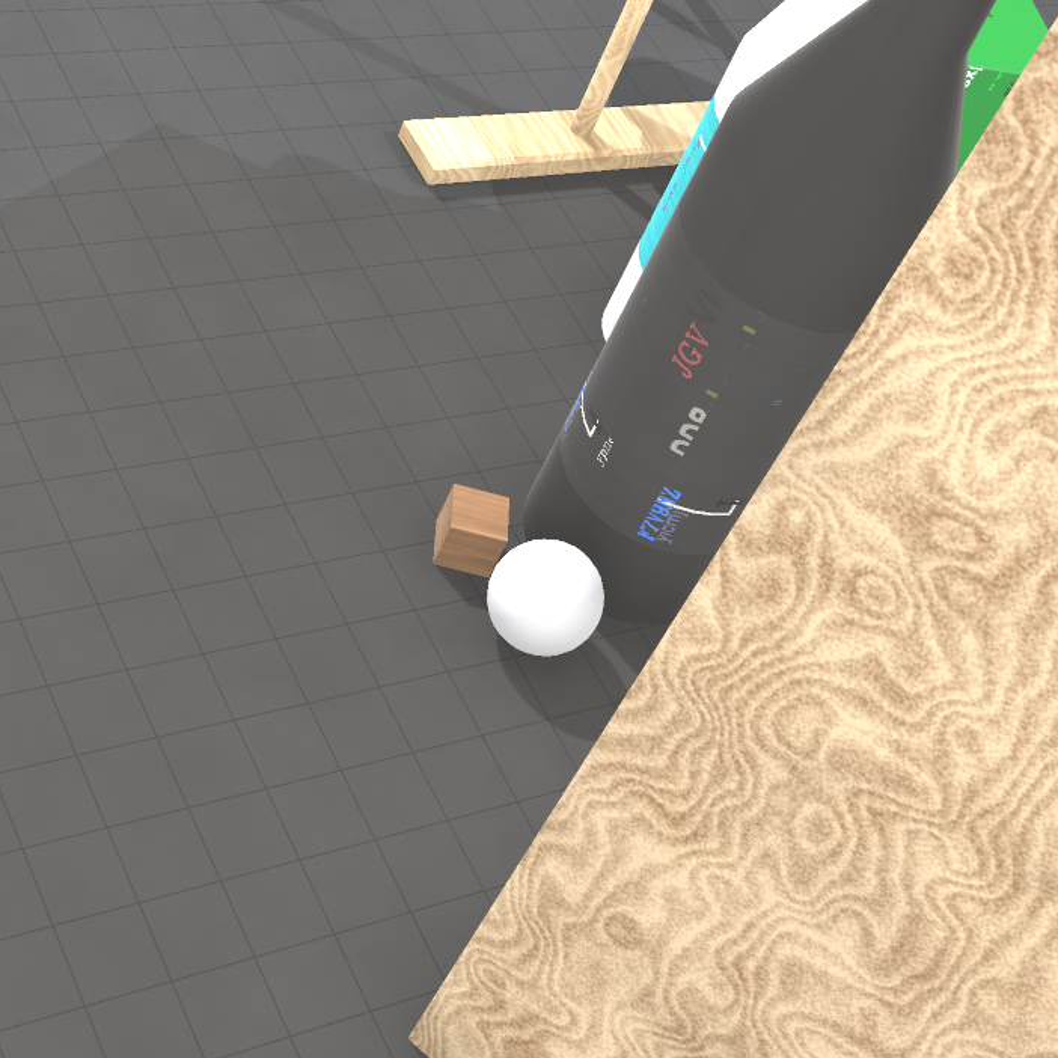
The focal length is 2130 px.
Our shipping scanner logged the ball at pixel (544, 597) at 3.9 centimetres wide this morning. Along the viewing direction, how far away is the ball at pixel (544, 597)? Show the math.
Physical span ≈ 3.9 cm (as stated)
Edges: (487, 598), (603, 598)
Apparent span = 603 - 487 = 116 px
Distance from the camera = focal length * physical span / apparent span = 2130 * 3.9 / 116 = 71.6 cm
